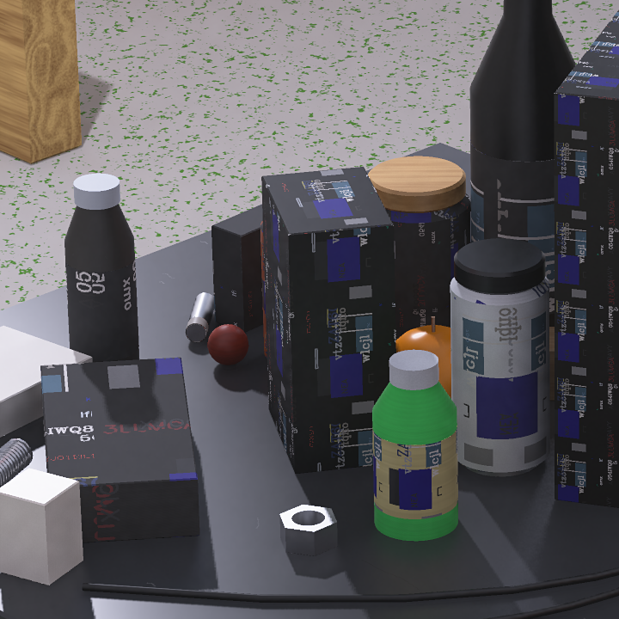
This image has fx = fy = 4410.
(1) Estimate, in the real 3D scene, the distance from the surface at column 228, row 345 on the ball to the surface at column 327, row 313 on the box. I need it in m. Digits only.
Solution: 0.19
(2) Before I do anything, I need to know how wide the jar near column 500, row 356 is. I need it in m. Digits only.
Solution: 0.06
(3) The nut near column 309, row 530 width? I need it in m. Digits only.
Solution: 0.03
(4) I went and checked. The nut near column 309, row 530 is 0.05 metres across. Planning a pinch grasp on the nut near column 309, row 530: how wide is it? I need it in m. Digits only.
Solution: 0.05
